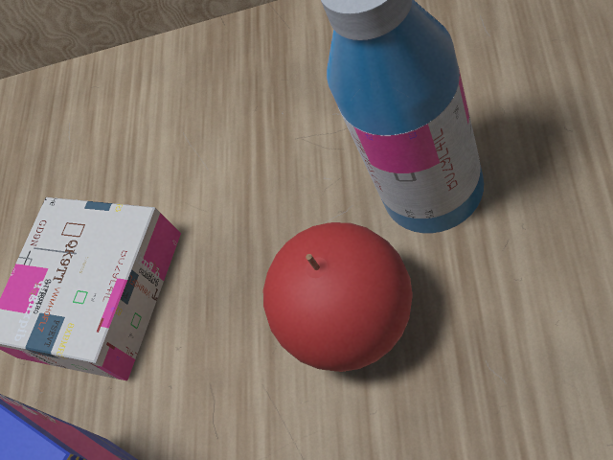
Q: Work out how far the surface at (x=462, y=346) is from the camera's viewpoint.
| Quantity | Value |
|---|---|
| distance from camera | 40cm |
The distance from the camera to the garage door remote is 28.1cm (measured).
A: 40cm
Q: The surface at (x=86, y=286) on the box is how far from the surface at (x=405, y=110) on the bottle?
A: approximately 22.9cm
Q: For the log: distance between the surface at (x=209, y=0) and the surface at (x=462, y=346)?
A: approximately 55cm
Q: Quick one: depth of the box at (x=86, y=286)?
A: approximately 45.2cm
